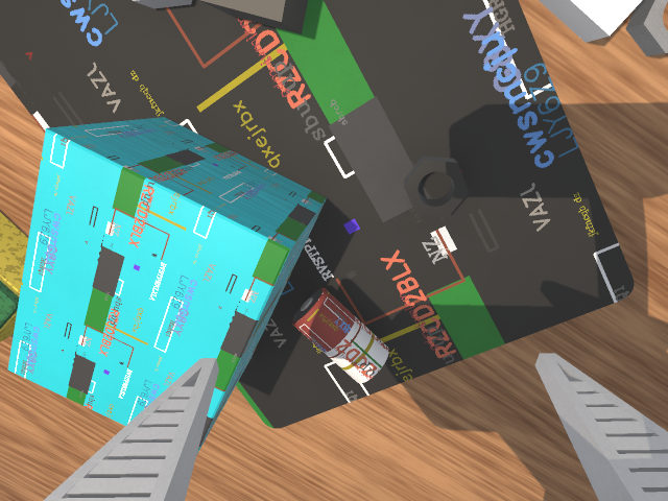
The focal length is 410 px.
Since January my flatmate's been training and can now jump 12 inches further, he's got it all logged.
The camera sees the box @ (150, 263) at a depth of 6 inches.
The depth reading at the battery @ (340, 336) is 8 inches.
